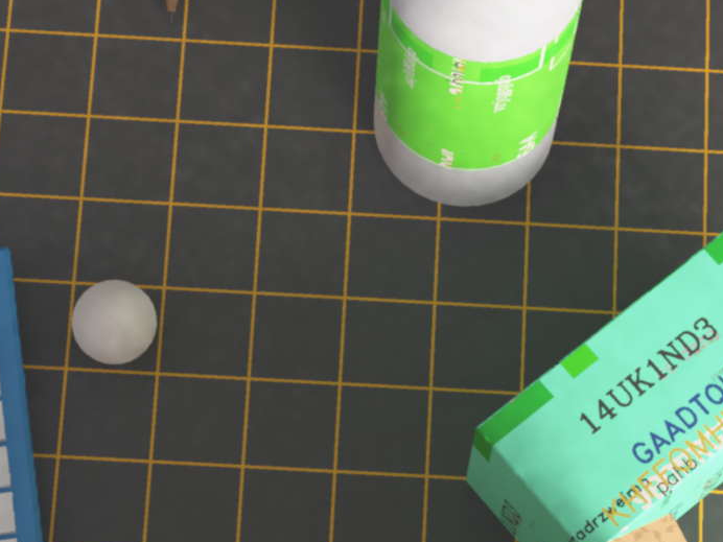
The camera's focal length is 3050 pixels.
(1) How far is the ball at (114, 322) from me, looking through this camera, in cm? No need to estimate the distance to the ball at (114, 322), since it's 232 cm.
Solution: 232 cm
